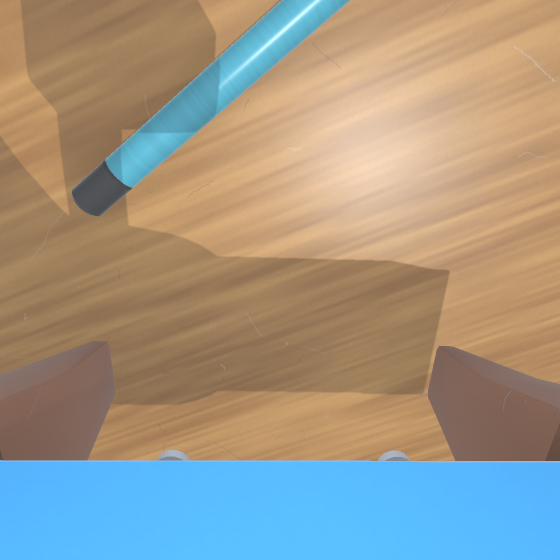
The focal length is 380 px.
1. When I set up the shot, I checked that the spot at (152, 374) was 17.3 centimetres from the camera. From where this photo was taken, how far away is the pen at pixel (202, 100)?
12 centimetres.
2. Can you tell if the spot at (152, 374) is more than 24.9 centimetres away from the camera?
No
